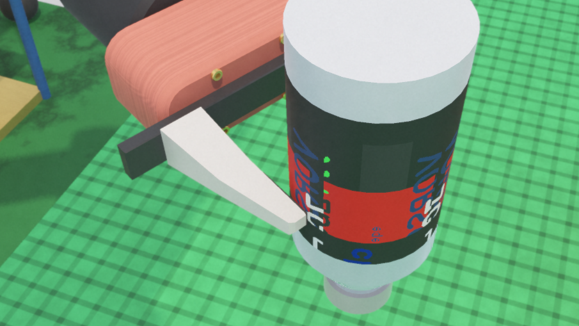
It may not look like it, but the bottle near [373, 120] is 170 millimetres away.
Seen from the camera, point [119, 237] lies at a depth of 1486 millimetres.
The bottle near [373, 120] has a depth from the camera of 170 millimetres.
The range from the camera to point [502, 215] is 1523 millimetres.
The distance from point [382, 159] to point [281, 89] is 86 millimetres.
